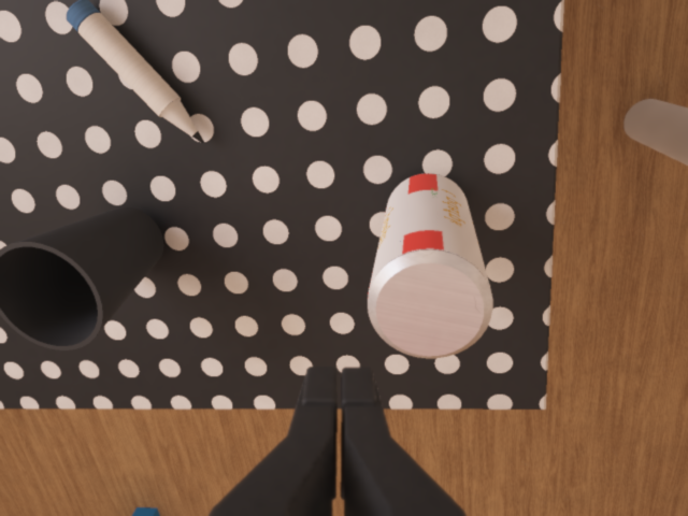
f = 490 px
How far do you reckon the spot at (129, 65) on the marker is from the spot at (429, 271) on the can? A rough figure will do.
In the real scene, the spot at (129, 65) on the marker and the spot at (429, 271) on the can are separated by 9 in, point to point.
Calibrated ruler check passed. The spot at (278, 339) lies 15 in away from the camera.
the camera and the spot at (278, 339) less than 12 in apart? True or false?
False.
